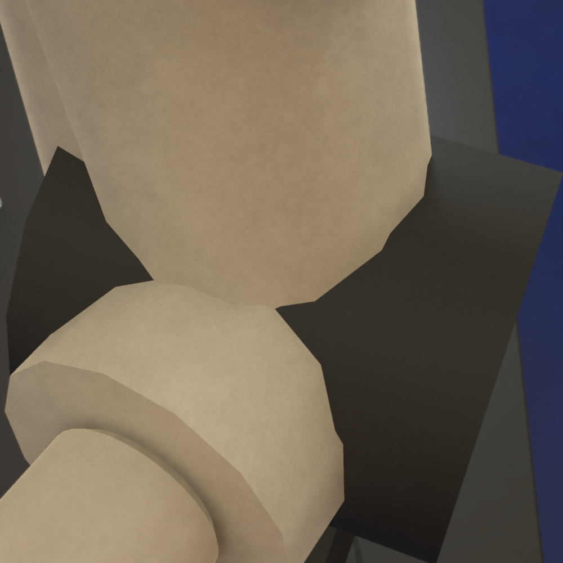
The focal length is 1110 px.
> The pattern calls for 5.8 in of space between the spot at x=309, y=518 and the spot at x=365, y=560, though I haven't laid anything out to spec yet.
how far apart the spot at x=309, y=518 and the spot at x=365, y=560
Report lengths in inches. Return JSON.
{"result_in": 15}
